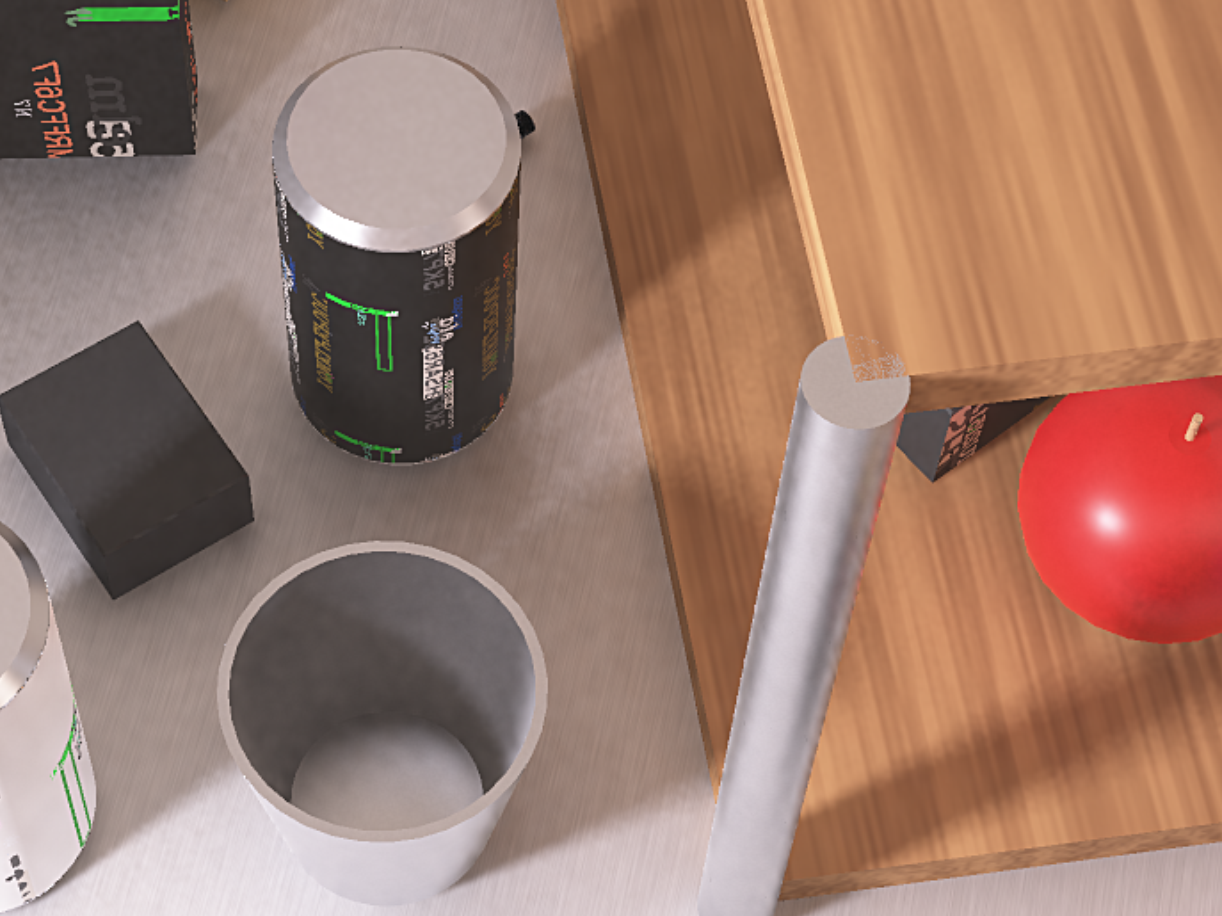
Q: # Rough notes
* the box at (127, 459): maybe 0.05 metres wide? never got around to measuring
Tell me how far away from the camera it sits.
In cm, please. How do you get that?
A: Real span ≈ 5.0 cm
Opposite edges: (52, 507), (200, 408)
Span in pixels = sqrt((200 - 52)^2 + (507 - 408)^2) = 178 px
Focal length ≈ 3030 px
Distance from the camera = focal length * real span / span in pixels = 3030 * 5.0 / 178 = 85.1 cm
